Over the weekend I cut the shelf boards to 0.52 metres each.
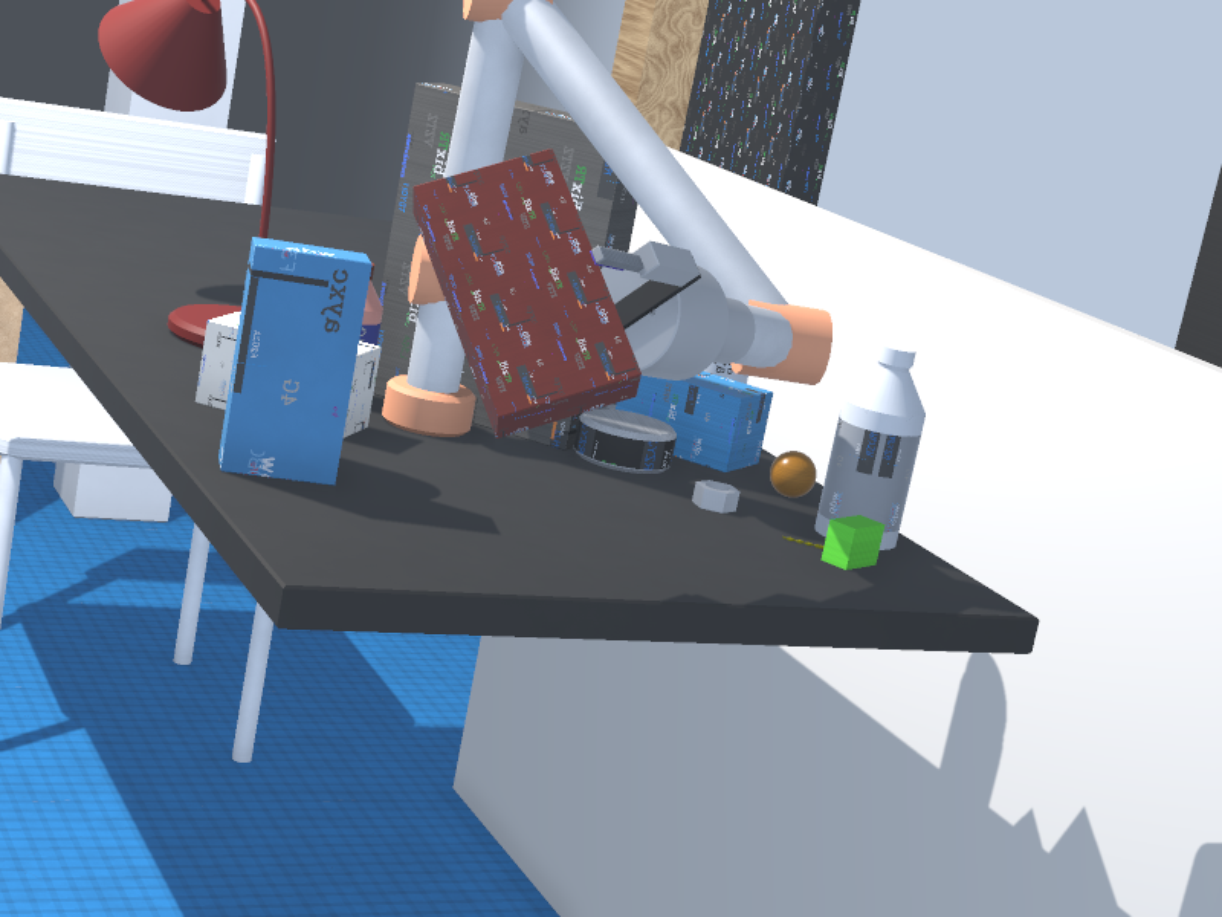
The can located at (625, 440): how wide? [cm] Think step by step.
Depth ≈ 190.0 cm
Edges: (576, 431), (672, 450)
Span in the image = √((672 - 576)² + (450 - 431)²) = 98 px
Focal length ≈ 2240 px
Real span = depth × span in the image / focal length = 190.0 × 98 / 2240 = 8.3 cm
